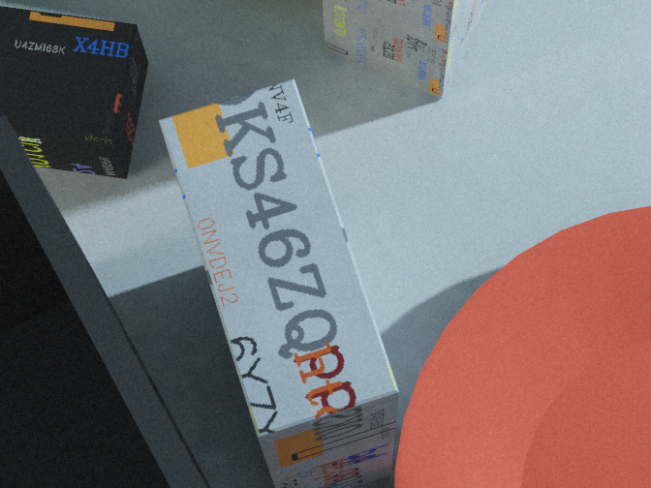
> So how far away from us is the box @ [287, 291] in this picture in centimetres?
51.5 cm
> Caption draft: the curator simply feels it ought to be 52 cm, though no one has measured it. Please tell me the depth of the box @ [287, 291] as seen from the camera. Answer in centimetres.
51.5 cm
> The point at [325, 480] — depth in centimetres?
62.5 cm
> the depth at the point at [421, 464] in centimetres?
64.7 cm
